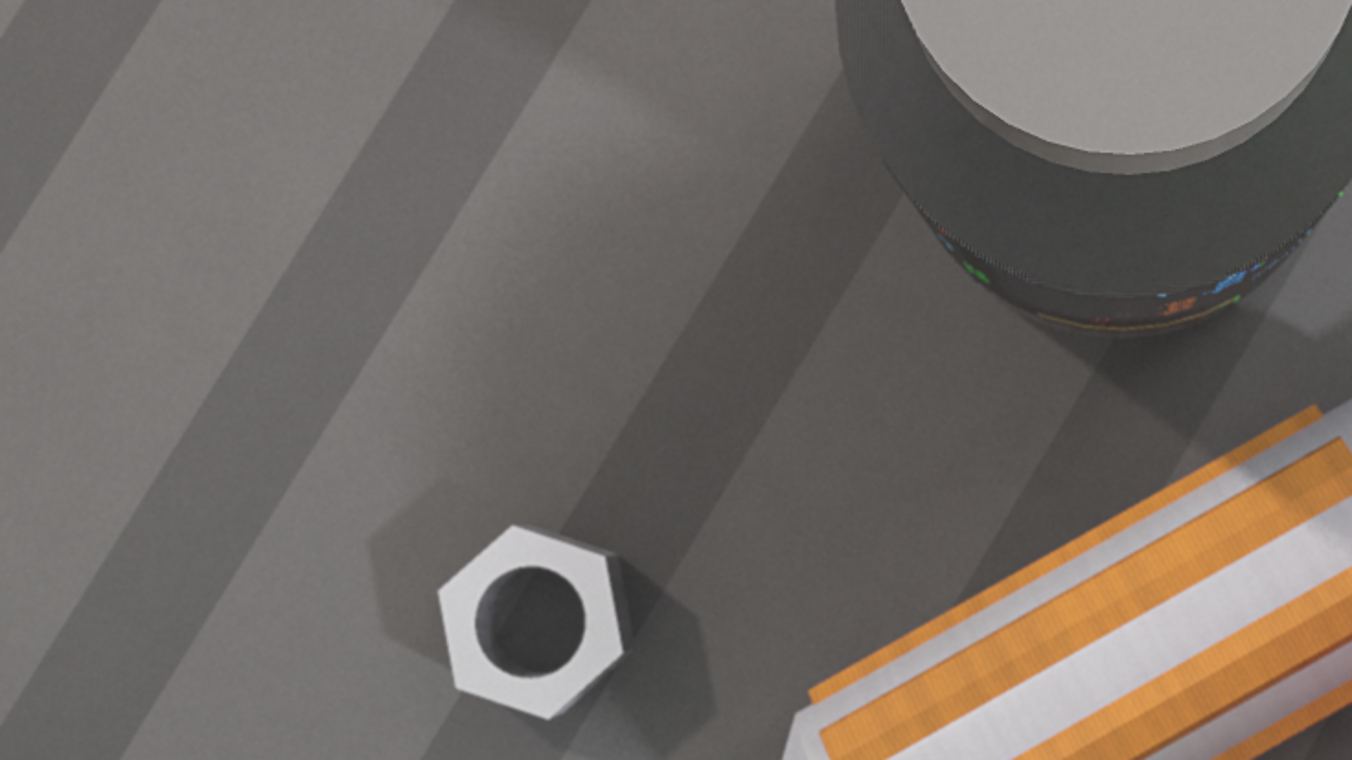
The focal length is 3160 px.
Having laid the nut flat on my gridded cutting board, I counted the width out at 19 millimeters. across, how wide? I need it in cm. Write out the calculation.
Physical span ~ 1.9 cm, as given
There's nothing to calculate: the width is 1.9 cm.
